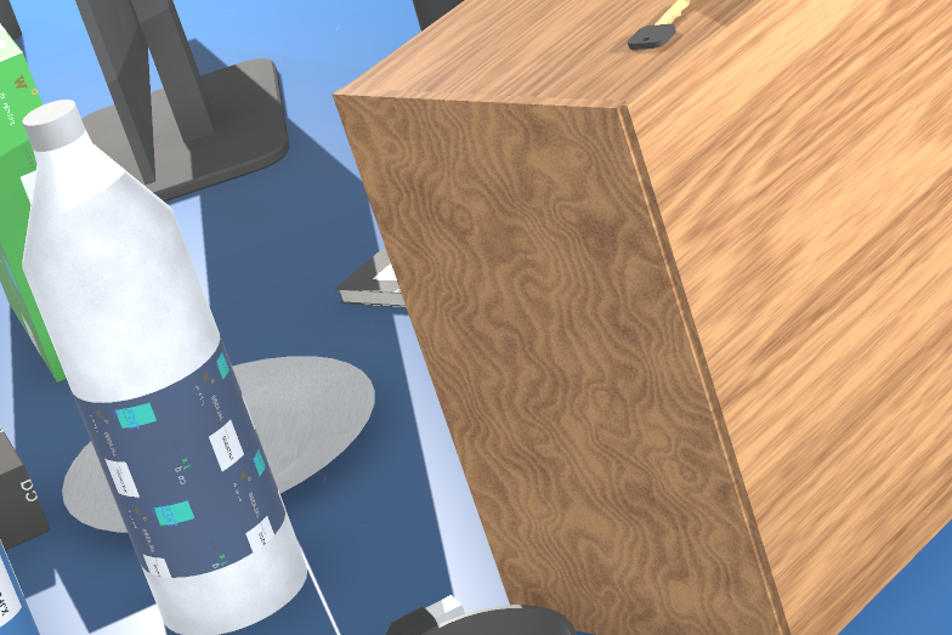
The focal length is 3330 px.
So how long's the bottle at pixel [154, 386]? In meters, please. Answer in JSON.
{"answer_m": 0.32}
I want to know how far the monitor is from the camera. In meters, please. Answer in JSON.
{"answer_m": 2.51}
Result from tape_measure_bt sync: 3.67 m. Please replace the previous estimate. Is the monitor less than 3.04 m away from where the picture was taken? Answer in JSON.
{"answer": false}
